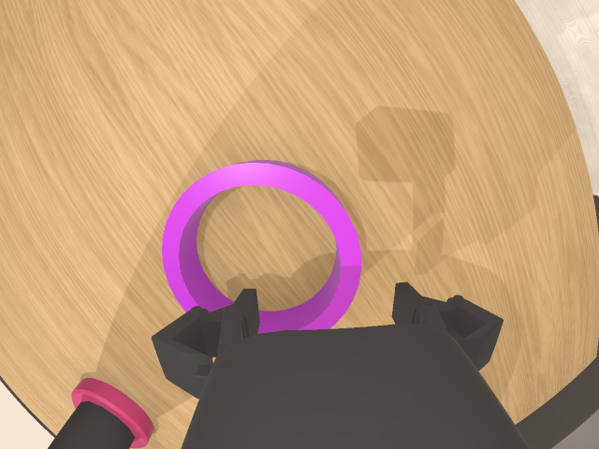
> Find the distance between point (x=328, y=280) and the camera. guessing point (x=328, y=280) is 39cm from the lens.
15.1cm
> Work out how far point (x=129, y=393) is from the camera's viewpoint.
19.3cm
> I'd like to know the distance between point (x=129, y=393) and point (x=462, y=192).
29.8cm
